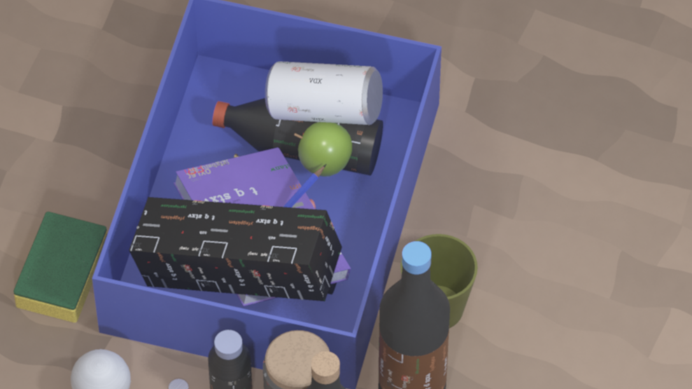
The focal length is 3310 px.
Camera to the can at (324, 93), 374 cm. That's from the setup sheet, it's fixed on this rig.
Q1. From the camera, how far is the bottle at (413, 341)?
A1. 354 cm.

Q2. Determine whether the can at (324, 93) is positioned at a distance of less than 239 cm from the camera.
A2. No.

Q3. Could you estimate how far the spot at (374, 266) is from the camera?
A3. 366 cm.

